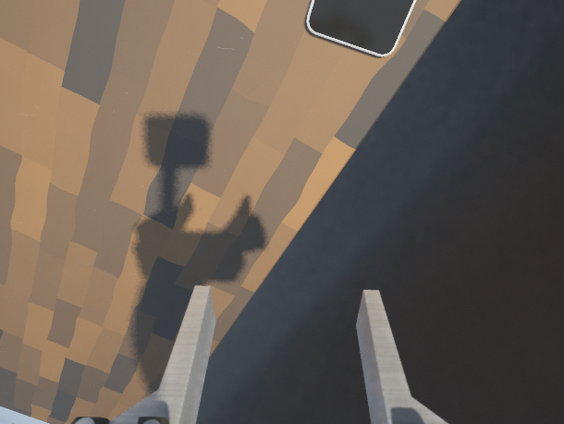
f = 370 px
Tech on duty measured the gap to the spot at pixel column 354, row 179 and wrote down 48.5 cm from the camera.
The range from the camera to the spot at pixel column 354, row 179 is 48.5 cm.
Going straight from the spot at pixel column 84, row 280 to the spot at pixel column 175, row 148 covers 23.1 cm.
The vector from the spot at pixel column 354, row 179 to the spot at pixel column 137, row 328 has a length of 34.6 cm.
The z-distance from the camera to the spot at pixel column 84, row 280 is 45.6 cm.
